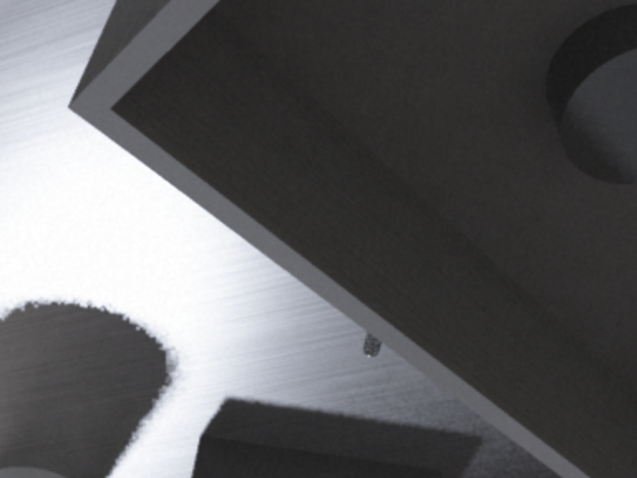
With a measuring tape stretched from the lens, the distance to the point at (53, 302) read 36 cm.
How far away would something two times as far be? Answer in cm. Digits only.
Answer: 72
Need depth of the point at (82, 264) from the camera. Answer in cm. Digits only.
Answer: 34.4
